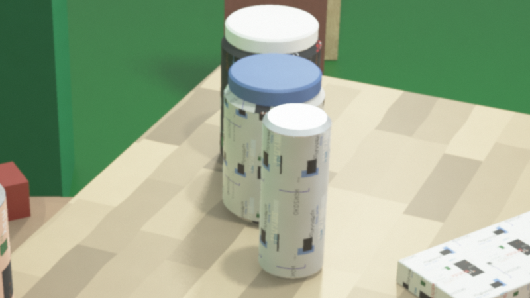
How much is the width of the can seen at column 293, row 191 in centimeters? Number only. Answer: 5.2
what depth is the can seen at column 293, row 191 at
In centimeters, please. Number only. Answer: 109.9
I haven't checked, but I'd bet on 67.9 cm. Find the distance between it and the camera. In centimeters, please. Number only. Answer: 109.9
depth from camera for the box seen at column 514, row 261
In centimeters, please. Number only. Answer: 113.5
